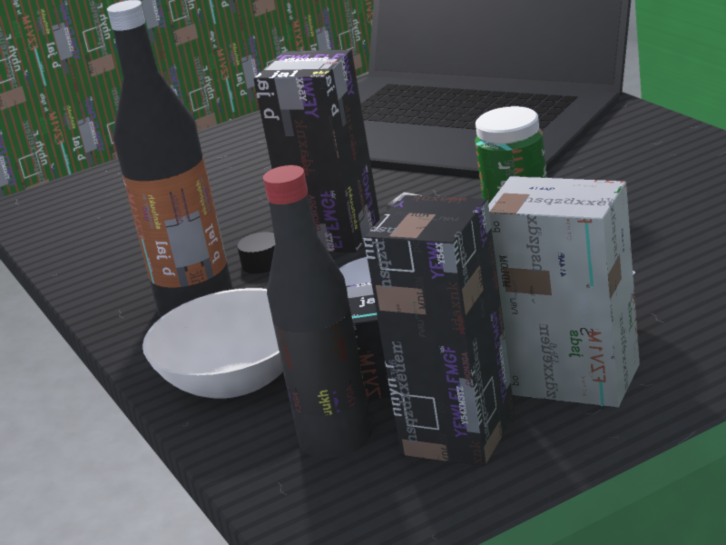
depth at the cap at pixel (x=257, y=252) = 1.372m
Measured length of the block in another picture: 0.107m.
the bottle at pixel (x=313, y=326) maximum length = 0.237m
